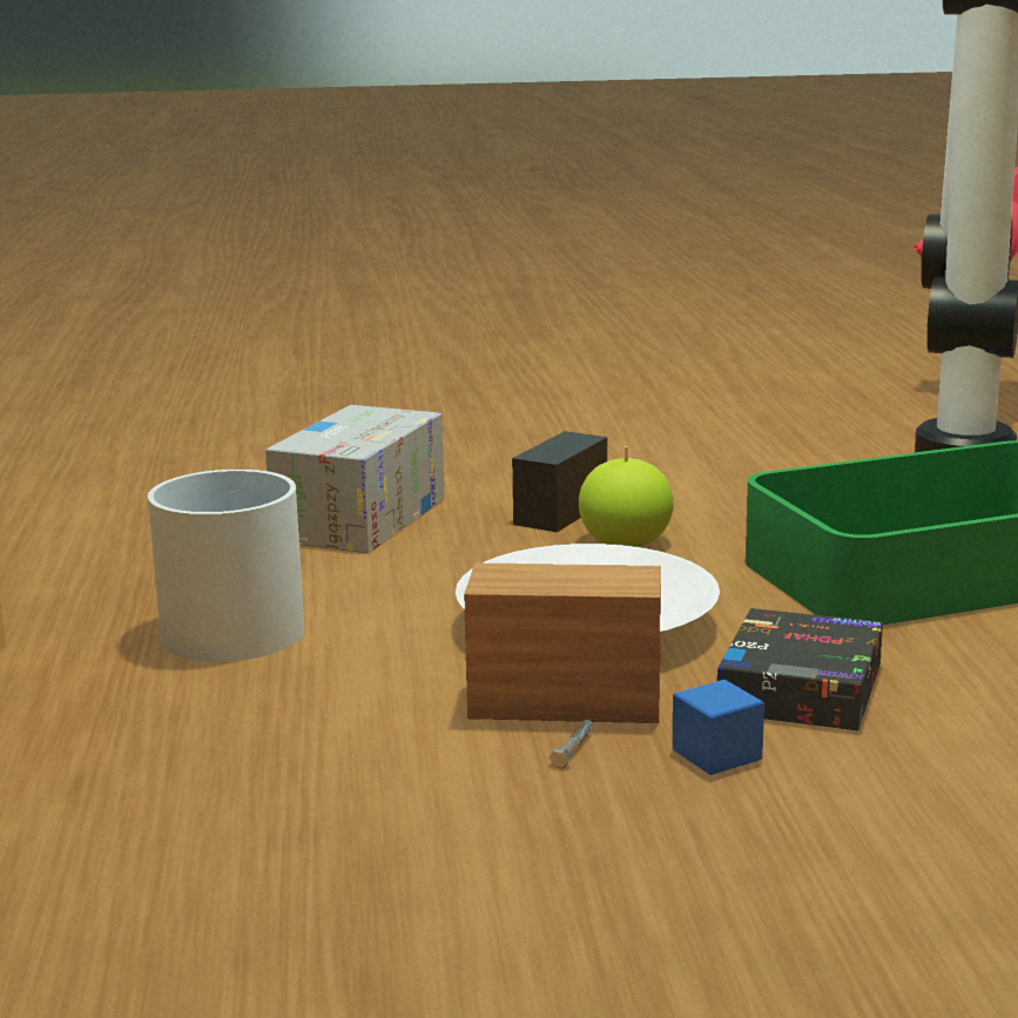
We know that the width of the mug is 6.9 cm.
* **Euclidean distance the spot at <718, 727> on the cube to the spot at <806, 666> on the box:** 7.3 cm
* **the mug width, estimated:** 6.9 cm
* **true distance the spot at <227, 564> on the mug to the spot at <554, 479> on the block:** 24.2 cm
